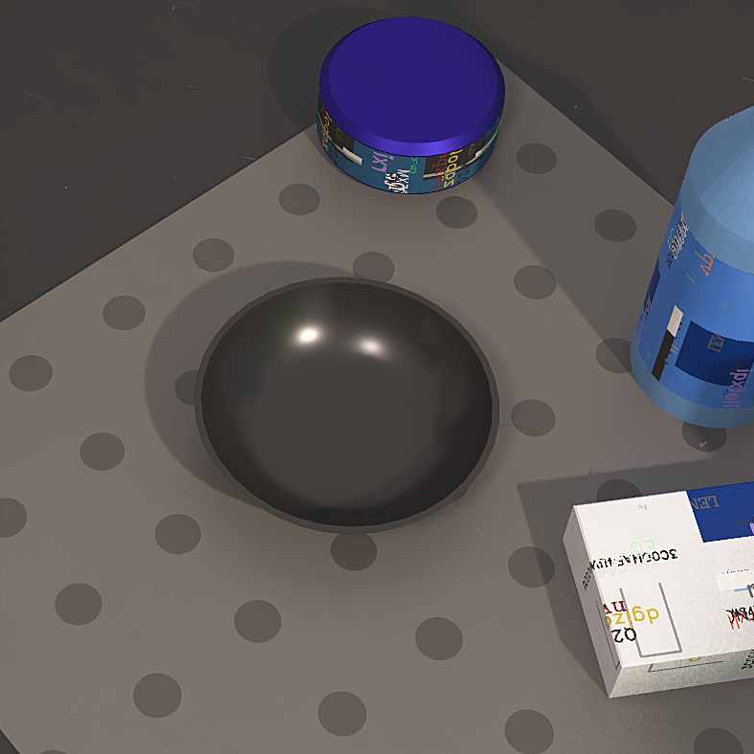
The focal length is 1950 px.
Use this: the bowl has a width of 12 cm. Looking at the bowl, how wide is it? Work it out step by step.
Real size ≈ 12.0 cm (from the question)
Answer: 12.0 cm
